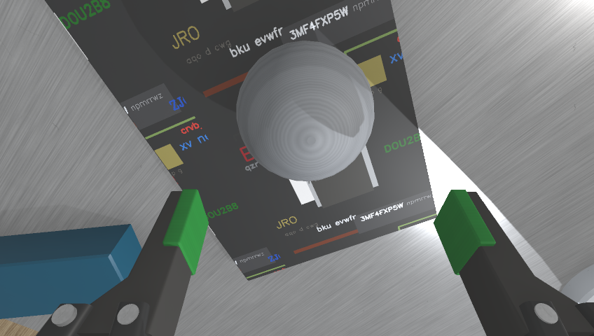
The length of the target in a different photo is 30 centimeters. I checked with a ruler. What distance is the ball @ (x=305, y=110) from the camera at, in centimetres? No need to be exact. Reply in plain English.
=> 11 centimeters from the camera.
